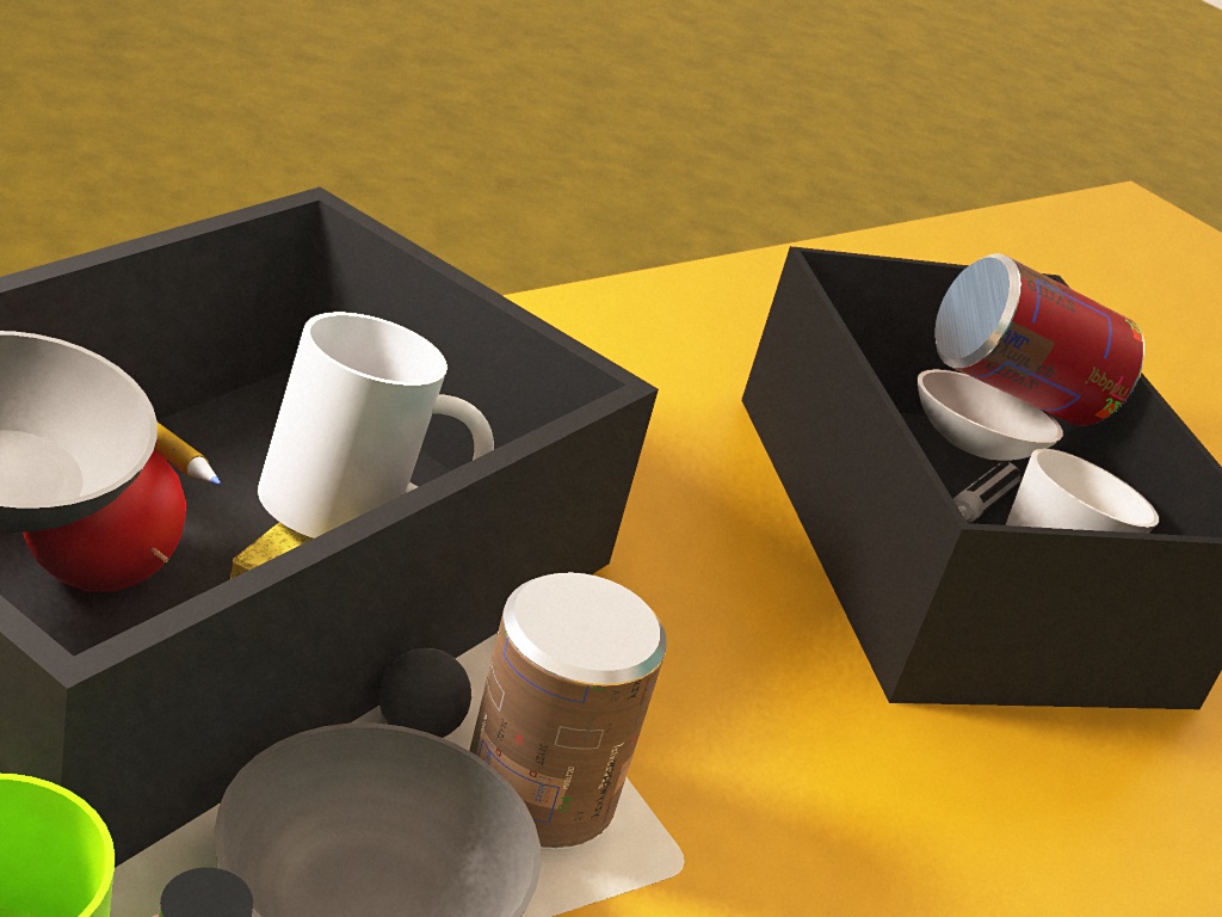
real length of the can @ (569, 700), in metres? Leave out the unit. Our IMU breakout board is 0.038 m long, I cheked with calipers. 0.108
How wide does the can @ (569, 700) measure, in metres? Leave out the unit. 0.072
